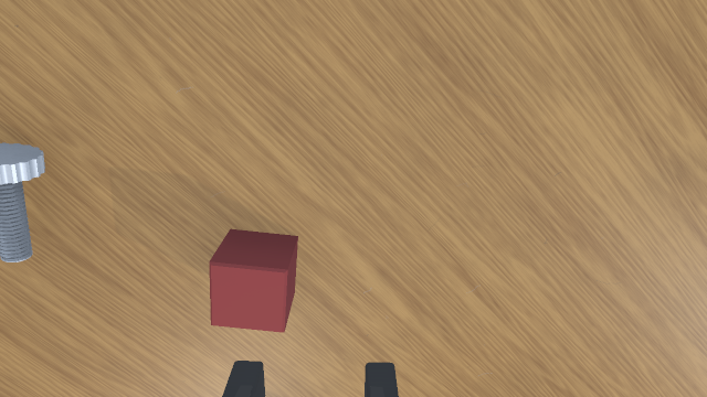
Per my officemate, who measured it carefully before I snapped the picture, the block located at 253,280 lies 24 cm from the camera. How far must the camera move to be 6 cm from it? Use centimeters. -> 18
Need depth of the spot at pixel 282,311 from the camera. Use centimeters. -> 25
